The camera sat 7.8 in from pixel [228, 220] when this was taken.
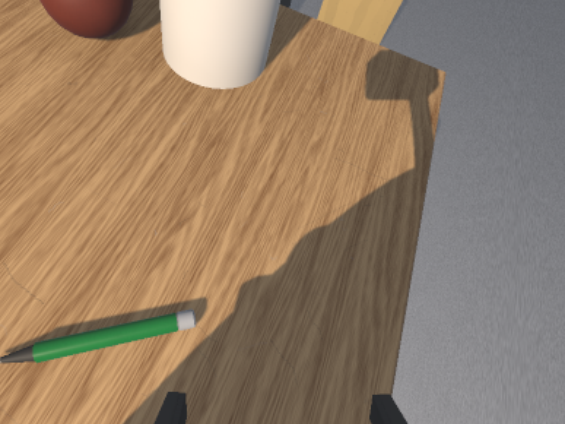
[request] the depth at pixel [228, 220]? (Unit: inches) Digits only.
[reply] 7.8
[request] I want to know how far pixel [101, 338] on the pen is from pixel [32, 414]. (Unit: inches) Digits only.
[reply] 1.5
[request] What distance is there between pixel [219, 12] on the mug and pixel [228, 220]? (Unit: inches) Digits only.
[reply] 4.7
